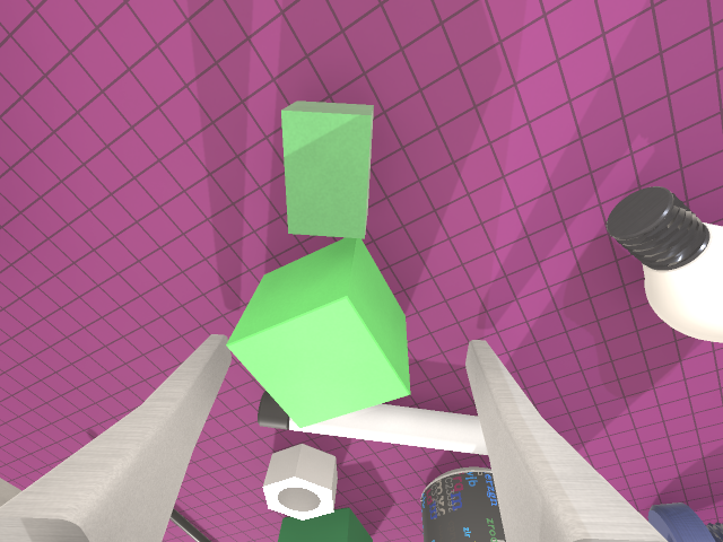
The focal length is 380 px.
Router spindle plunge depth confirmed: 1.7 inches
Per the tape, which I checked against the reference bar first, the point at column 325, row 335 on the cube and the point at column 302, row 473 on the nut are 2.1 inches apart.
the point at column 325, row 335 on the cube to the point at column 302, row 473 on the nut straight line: 2.1 inches.
